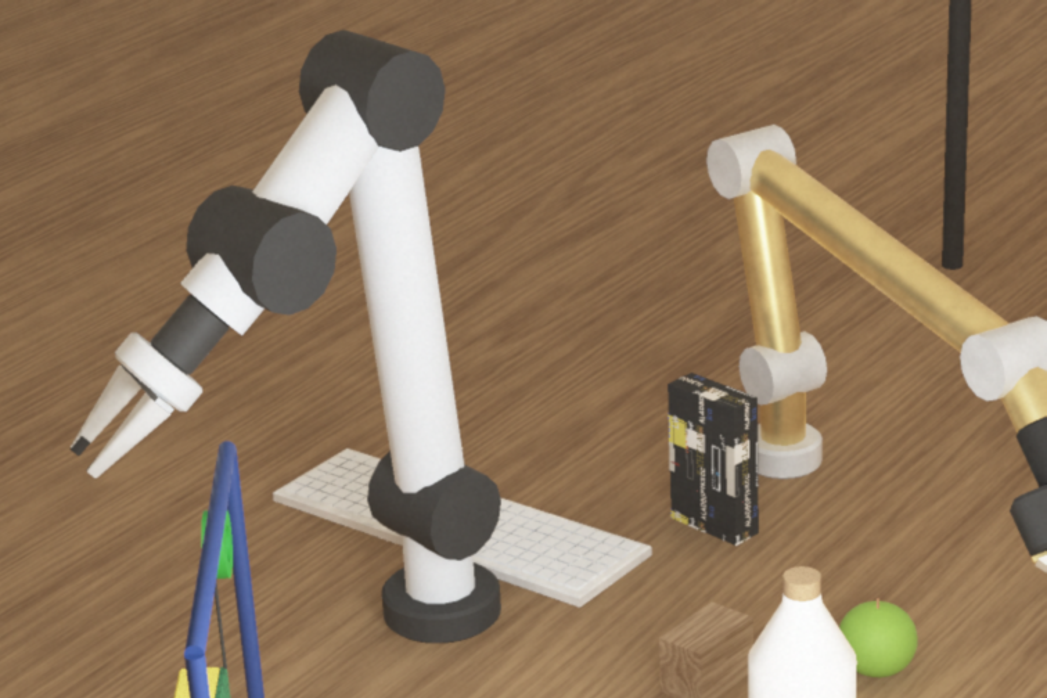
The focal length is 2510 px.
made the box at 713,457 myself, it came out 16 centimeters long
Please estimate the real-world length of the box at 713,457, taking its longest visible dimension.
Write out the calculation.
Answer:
Physical size: about 16.0 cm (given)
Answer: 16.0 cm
